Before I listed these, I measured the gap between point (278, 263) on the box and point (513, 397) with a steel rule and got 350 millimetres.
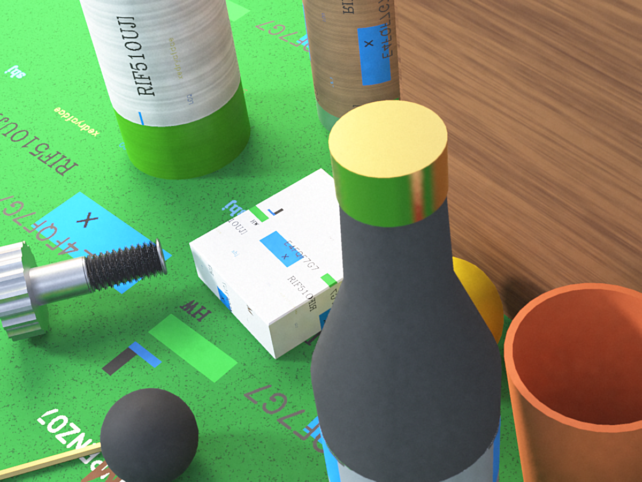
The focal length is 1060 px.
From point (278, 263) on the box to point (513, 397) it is 350 millimetres.
